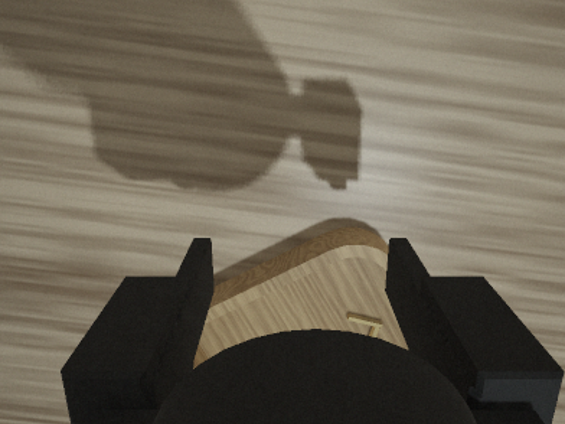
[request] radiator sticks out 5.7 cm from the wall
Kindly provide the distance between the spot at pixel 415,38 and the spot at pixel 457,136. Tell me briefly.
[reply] Straight line: 5.1 cm.
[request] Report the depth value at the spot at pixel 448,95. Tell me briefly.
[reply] Close to 19.9 cm.
